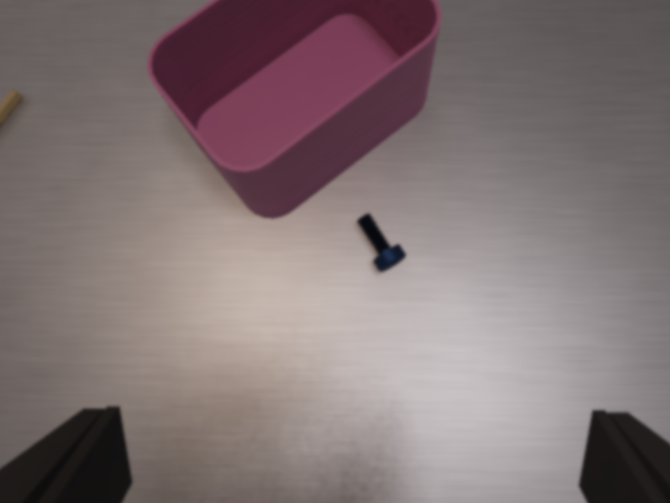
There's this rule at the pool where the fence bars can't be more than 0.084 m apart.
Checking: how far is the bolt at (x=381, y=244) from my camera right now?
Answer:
The range from the camera to the bolt at (x=381, y=244) is 0.331 m.
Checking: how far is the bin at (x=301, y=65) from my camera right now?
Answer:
The distance between the lens and the bin at (x=301, y=65) is 0.372 m.
